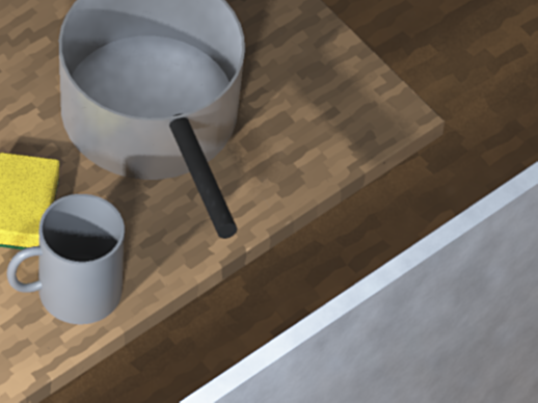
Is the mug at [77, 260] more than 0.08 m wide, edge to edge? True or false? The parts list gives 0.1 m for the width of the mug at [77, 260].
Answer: true
